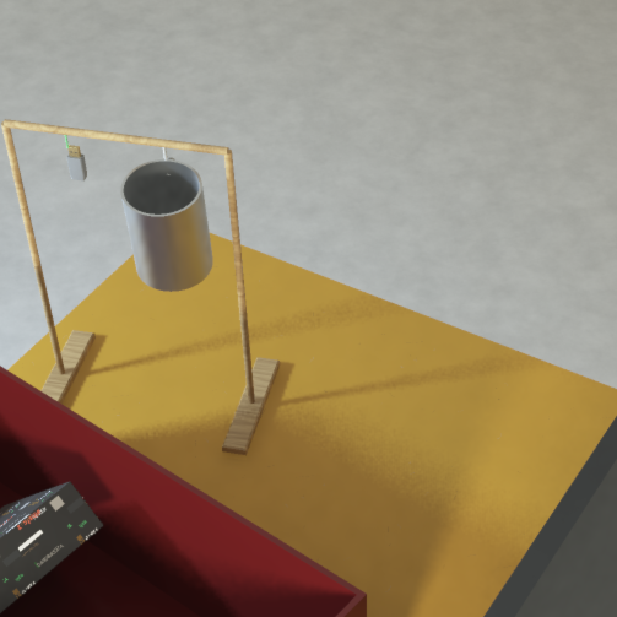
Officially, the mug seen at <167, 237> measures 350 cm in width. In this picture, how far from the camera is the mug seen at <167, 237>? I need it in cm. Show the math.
350 cm can't be right, so I'll go by the picture.
Real size ≈ 8.3 cm
Endpoints: (128, 233), (207, 217)
Apparent size = √((207 − 128)² + (233 − 217)²) = 81 px
Focal length ≈ 1450 px
Distance = focal length × real size / apparent size = 1450 × 8.3 / 81 = 148.6 cm
